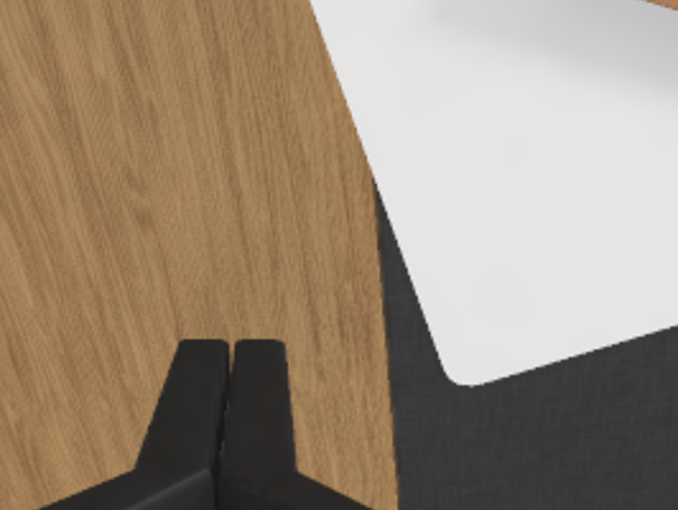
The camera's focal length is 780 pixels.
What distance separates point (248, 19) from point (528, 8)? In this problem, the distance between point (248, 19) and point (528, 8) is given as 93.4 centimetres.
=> 93.4 centimetres.
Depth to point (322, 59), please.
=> Approx. 125.9 centimetres.
